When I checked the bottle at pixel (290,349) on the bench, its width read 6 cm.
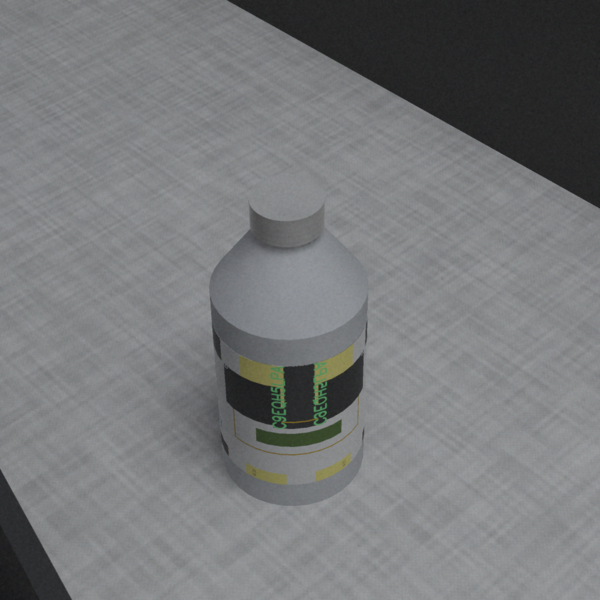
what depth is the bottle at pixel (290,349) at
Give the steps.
True span = 6.0 cm (from the question)
Edge pixels: (213, 339), (366, 339)
Span in the image = 366 - 213 = 153 px
Focal length ≈ 1290 px
Depth = focal length * true span / span in the image = 1290 * 6.0 / 153 = 50.6 cm
